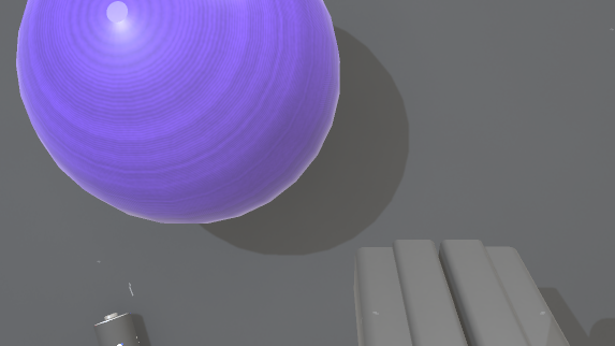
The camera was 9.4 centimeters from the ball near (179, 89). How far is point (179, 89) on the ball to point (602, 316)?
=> 14.2 centimeters.
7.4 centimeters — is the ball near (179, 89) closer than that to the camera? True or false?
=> False.
